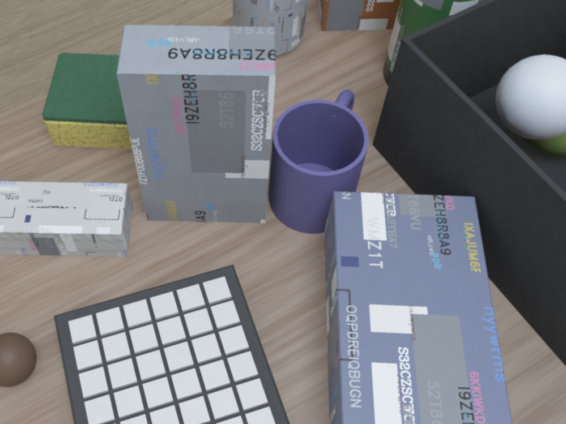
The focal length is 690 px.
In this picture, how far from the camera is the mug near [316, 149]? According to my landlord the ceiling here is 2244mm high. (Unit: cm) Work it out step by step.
Actual span ~ 9.9 cm
Edges: (313, 233), (323, 100)
Span in pixels = sqrt((323 - 313)**2 + (233 - 100)**2) = 133 px
Distance = focal length * actual span / span in pixels = 690 * 9.9 / 133 = 51.4 cm
